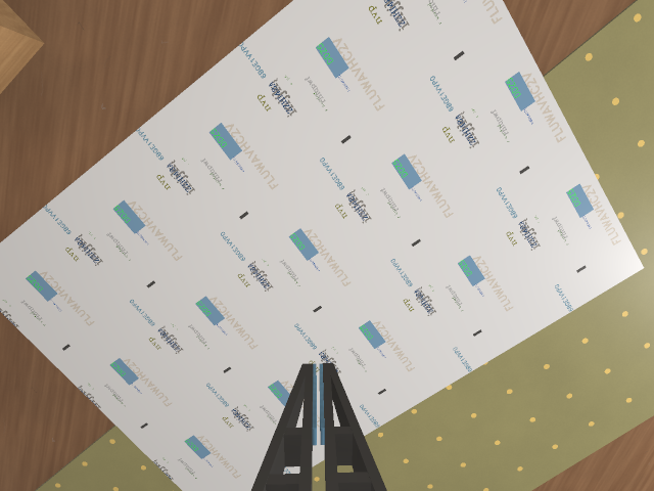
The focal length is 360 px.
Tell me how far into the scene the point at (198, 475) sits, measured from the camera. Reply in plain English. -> Roughly 23 cm from the viewpoint.
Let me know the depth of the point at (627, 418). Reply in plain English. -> The depth is 22 cm.
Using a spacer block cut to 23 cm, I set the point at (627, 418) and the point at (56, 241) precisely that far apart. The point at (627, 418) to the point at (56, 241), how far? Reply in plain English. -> I'll go with the given 23 cm.
